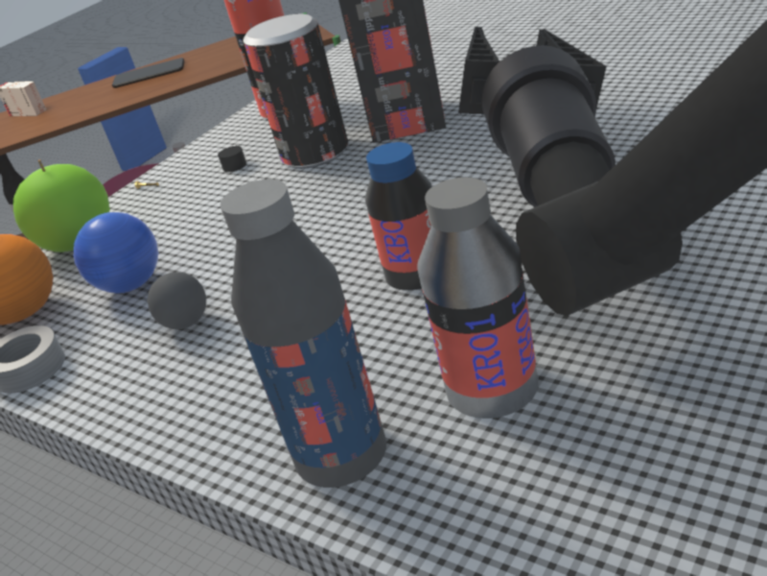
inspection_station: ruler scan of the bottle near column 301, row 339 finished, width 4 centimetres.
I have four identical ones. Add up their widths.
16 centimetres.
